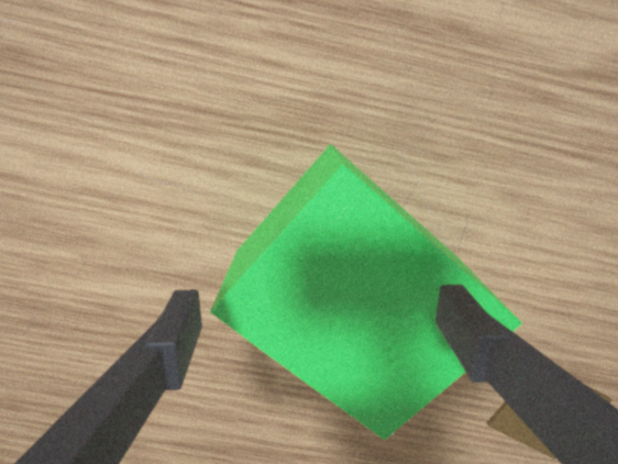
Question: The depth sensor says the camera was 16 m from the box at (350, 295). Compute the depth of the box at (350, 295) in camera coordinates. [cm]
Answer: About 15.7 centimetres, going by the photo. Is 16 m a typo?

